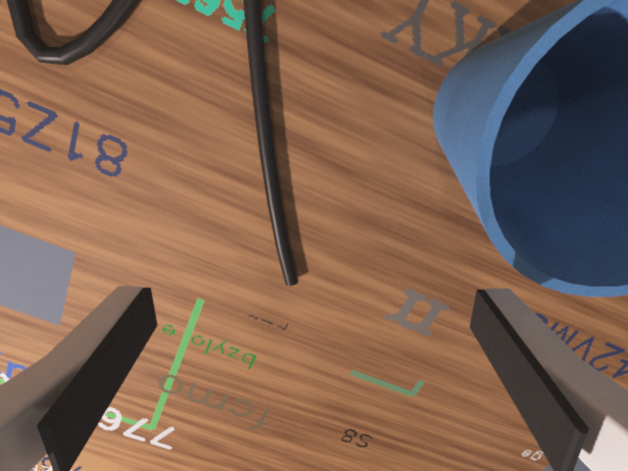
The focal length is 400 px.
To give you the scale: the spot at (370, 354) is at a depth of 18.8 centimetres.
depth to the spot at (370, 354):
18.8 centimetres.
